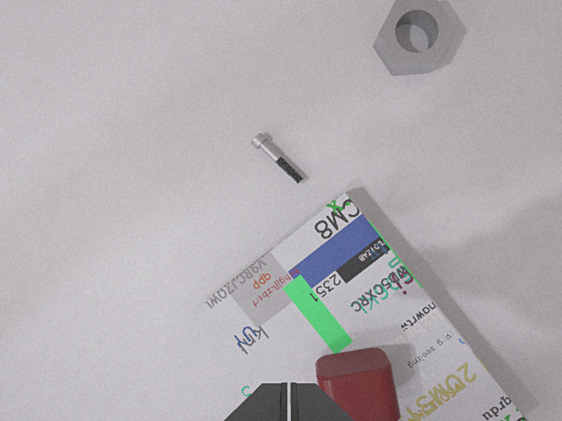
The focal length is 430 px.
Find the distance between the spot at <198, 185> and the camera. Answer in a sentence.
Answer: It's 276mm away.
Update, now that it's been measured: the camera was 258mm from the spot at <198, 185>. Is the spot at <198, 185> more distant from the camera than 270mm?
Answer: no
